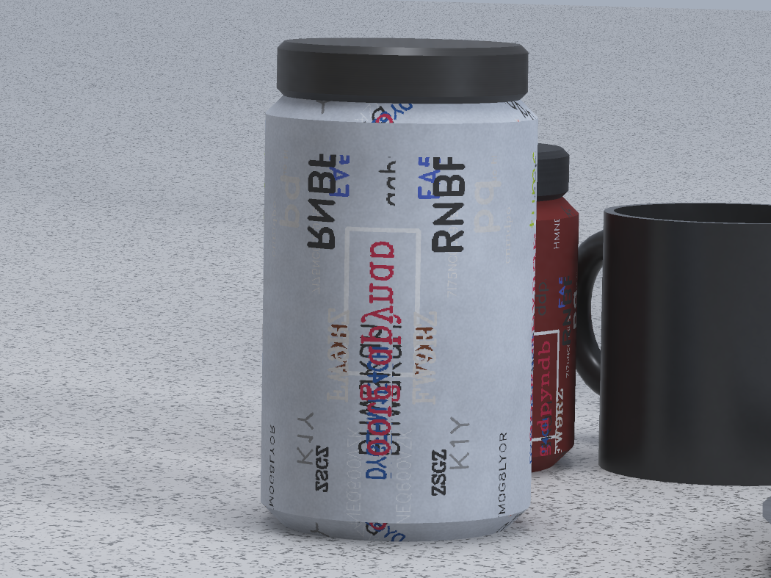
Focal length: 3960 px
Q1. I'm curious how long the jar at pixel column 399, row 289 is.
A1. 136 millimeters

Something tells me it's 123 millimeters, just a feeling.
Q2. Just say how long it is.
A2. 136 millimeters

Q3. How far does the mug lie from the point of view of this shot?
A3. 1181 millimeters

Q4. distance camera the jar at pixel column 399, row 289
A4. 1060 millimeters

